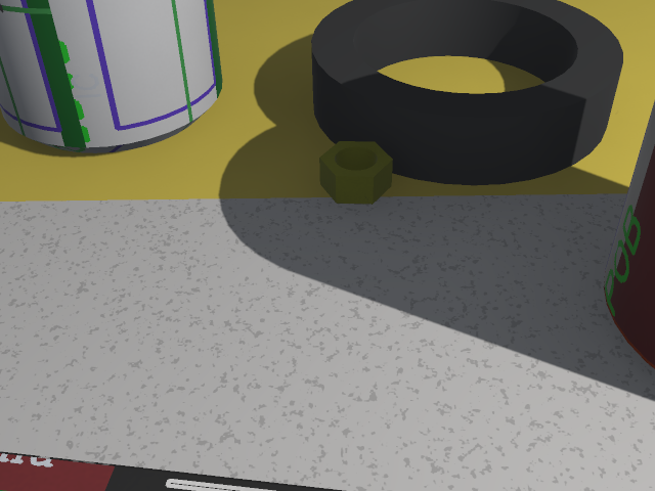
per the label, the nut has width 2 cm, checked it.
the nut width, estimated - 2 cm.
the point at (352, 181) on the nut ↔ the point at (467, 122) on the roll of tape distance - 3 cm.
